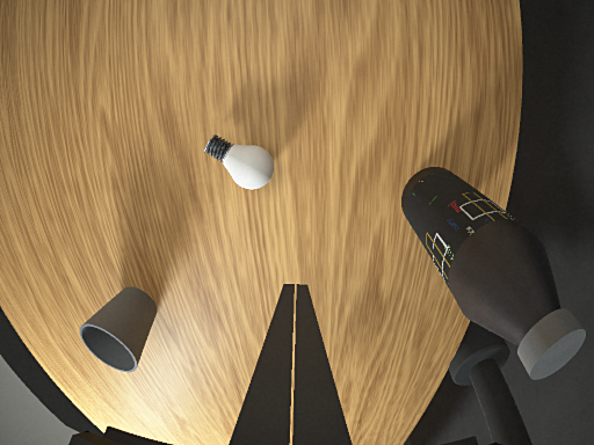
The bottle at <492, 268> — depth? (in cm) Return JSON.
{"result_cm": 10.9}

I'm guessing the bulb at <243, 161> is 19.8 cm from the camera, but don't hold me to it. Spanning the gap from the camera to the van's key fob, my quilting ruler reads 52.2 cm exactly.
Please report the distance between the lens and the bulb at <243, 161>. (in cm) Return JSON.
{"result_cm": 19.5}

